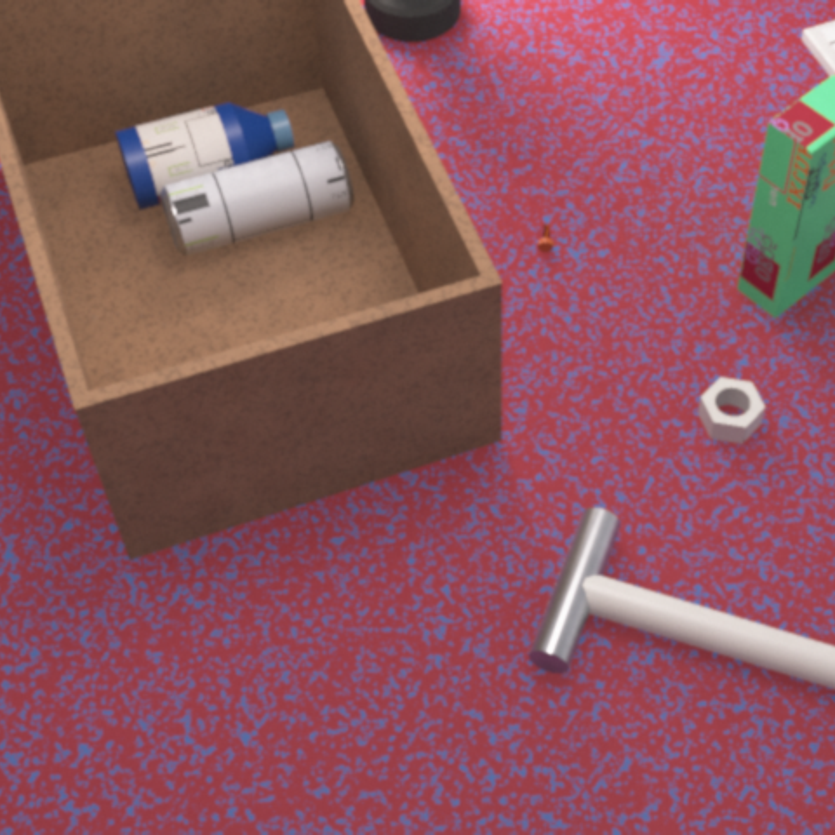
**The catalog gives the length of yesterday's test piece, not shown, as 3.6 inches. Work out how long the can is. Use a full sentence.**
The true length of the can, not its pixel size, is 5.3 inches.

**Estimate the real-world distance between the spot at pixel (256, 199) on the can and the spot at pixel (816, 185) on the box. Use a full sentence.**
In the real scene, the spot at pixel (256, 199) on the can and the spot at pixel (816, 185) on the box are separated by 15.8 inches, point to point.

